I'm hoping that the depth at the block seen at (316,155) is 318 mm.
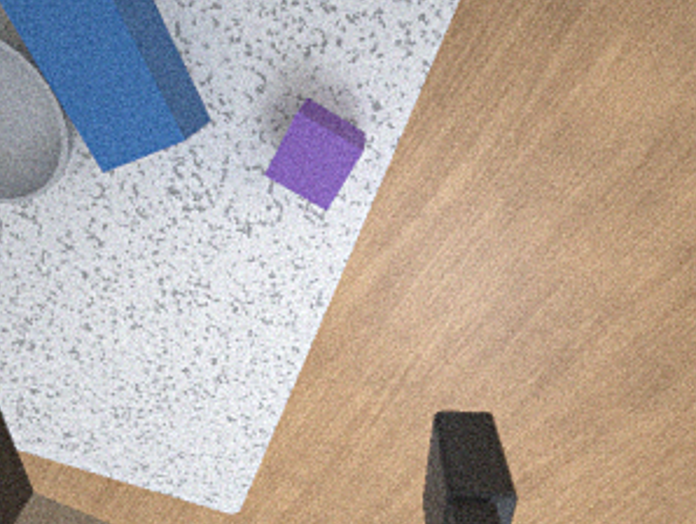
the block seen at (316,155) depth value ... 259 mm
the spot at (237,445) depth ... 399 mm
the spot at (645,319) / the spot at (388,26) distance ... 231 mm
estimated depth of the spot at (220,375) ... 369 mm
